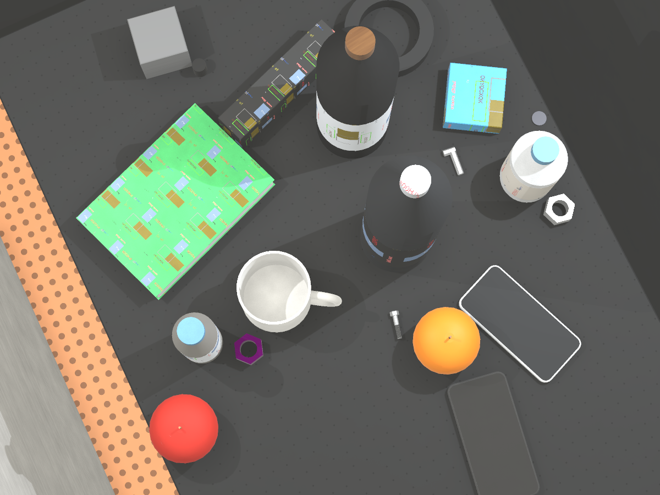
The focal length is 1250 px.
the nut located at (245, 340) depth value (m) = 1.49
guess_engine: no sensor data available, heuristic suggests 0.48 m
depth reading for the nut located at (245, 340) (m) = 1.49
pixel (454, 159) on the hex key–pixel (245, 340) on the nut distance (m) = 0.34
